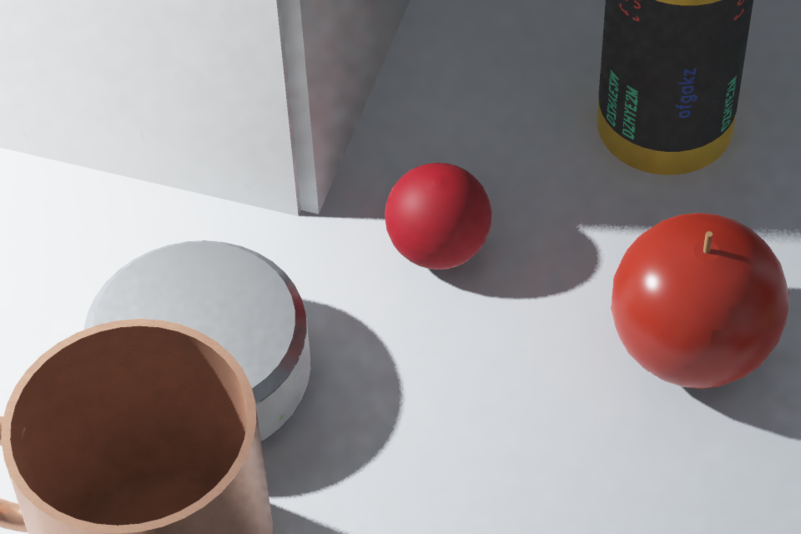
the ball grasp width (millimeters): 42
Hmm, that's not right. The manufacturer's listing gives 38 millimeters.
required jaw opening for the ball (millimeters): 38
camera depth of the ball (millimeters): 749
